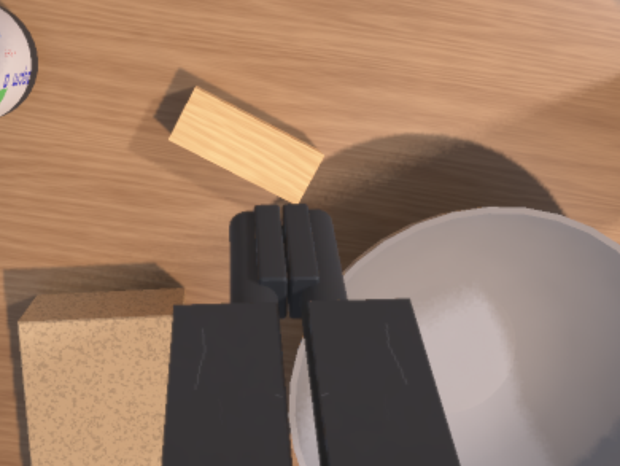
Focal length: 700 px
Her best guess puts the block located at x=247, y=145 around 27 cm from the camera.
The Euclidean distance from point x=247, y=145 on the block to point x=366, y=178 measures 7.2 cm.
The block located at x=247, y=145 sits 34.7 cm from the camera.
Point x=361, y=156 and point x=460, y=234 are 6.4 cm apart.
